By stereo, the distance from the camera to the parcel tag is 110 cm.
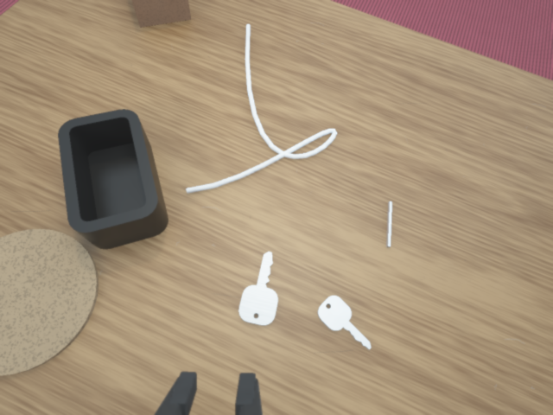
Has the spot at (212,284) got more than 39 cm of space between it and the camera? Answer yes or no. no
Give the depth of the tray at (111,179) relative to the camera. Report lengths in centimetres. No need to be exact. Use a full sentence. Relative to the camera, the tray at (111,179) sits at a depth of 28 cm.
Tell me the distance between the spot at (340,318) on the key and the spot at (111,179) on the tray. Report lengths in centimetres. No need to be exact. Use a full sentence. Between the spot at (340,318) on the key and the spot at (111,179) on the tray, the distance is 21 cm.
